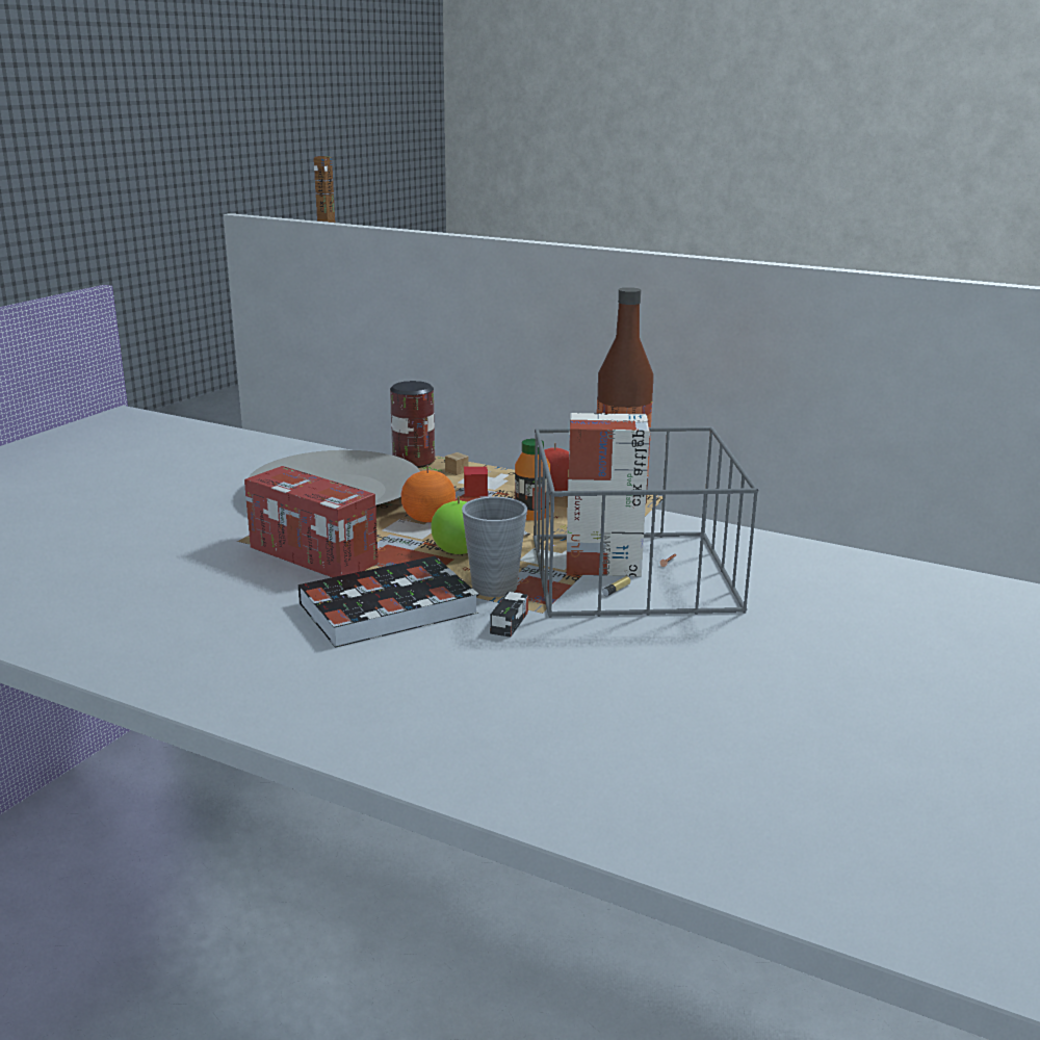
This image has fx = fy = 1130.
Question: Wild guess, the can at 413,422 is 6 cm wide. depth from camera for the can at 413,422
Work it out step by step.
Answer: True span ≈ 6.4 cm
Edge pixels: (391, 424), (434, 424)
Span in pixels = 434 − 391 = 43 px
Depth = focal length × true span ÷ span in pixels = 1130 × 6.4 ÷ 43 = 168.2 cm
